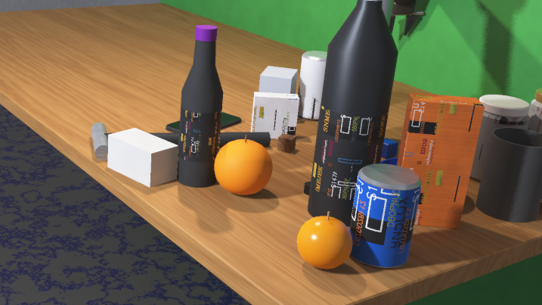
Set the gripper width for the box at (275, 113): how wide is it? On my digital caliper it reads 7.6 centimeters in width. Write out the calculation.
Actual size = 7.6 cm (your figure)
So the width is 7.6 cm.
